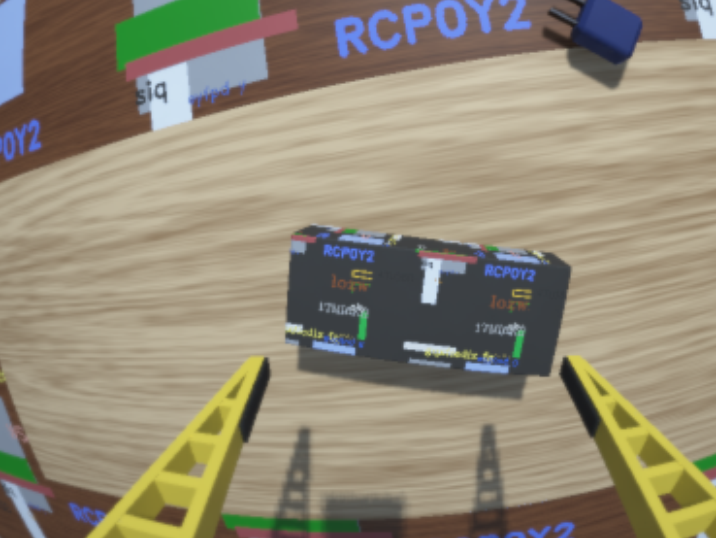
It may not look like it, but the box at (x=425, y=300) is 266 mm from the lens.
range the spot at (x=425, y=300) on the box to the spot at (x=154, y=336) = 243 mm.
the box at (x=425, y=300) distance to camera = 266 mm.
